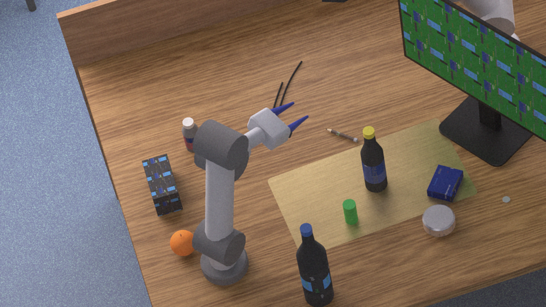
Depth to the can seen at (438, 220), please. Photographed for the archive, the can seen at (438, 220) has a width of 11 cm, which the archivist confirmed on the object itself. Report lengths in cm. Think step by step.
Physical span = 11.0 cm (your figure)
Opposite edges: (422, 220), (455, 220)
Apparent span = 455 - 422 = 33 px
Focal length ≈ 1970 px
Distance from the camera = focal length * physical span / apparent span = 1970 * 11.0 / 33 = 656.7 cm
